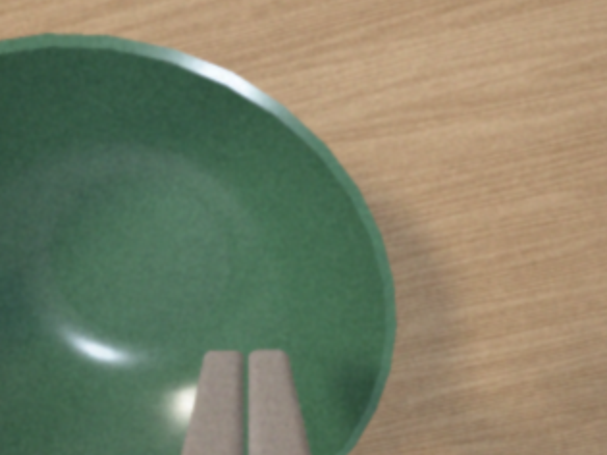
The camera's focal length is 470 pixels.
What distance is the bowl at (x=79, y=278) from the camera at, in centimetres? ~18 centimeters
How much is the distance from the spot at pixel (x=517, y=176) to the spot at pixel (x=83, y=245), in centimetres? ~17 centimeters
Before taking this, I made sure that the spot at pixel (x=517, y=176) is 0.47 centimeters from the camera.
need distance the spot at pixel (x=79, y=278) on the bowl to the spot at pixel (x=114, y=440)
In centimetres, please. ~6 centimeters
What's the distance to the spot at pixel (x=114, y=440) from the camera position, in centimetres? ~18 centimeters
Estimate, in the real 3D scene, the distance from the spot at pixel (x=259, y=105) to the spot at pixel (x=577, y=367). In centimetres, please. ~19 centimeters
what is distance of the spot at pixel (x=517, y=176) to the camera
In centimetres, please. It looks closer to 19 centimeters, so I'd double-check that 0.47 centimeters.
